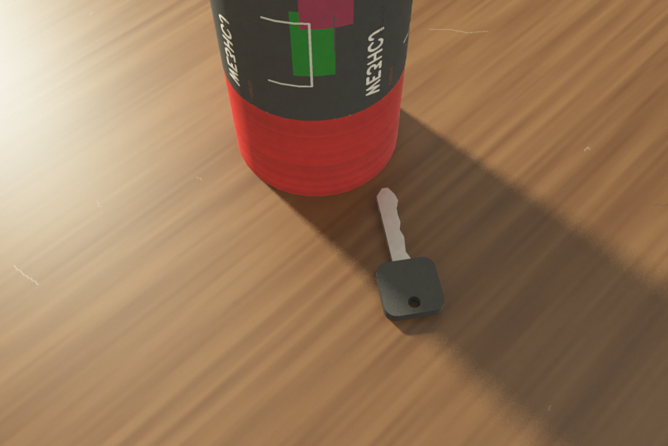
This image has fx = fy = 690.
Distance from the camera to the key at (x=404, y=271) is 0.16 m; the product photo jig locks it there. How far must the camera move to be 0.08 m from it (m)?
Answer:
0.08
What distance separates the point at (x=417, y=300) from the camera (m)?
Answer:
0.157
